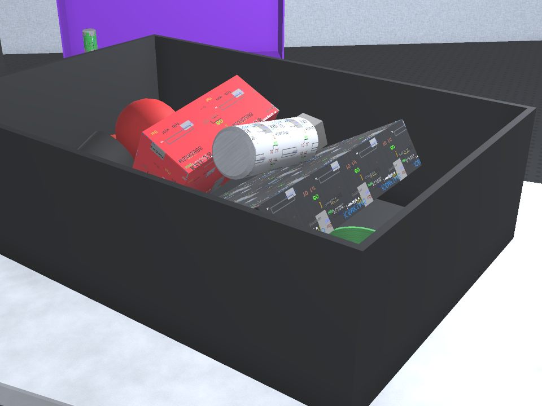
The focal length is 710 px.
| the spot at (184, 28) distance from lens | 118.9 in |
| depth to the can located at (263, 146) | 27.8 in |
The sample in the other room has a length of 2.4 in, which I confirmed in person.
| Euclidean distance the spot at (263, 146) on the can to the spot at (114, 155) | 9.5 in |
